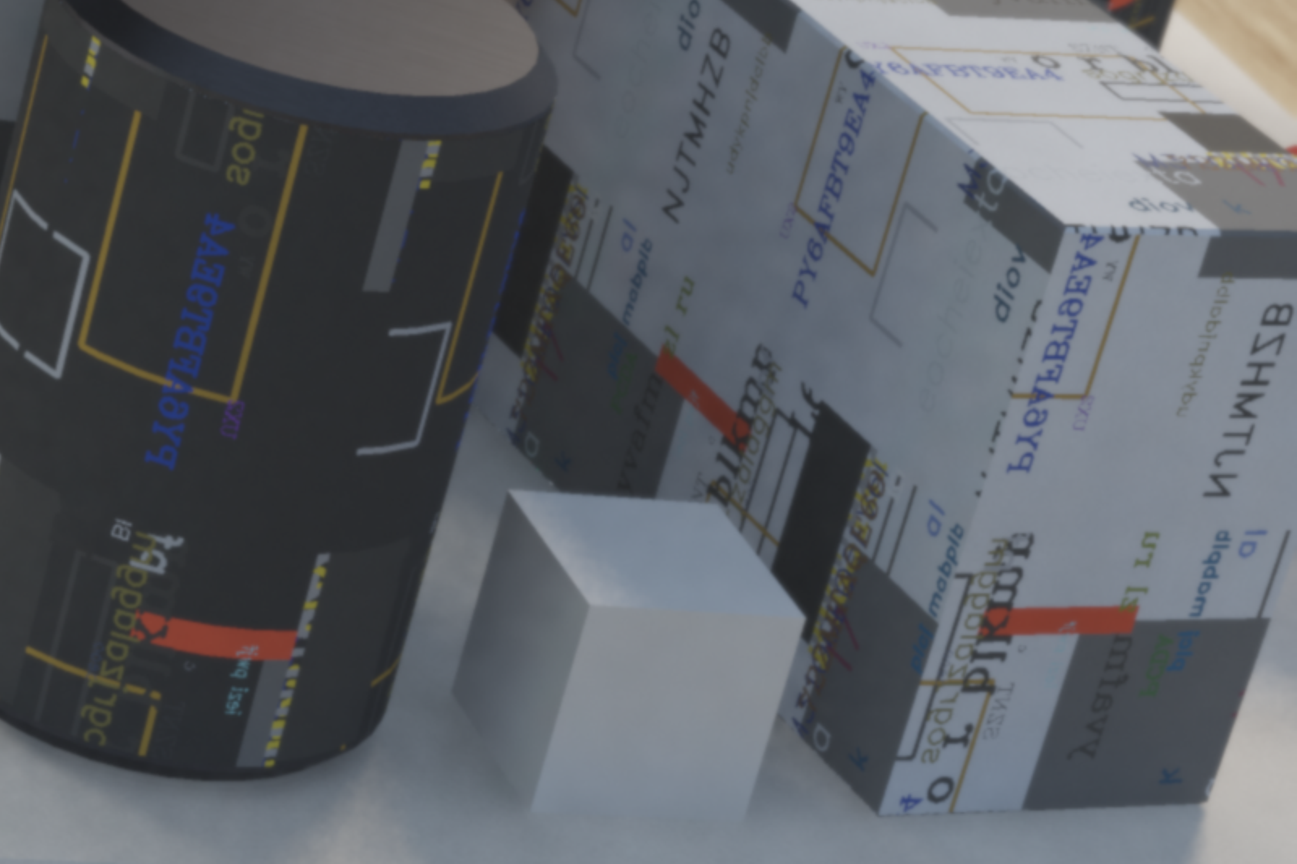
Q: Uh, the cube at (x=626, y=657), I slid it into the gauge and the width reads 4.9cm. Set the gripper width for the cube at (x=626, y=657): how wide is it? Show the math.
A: Actual size ≈ 4.9 cm (your figure)
So the width is 4.9 cm.
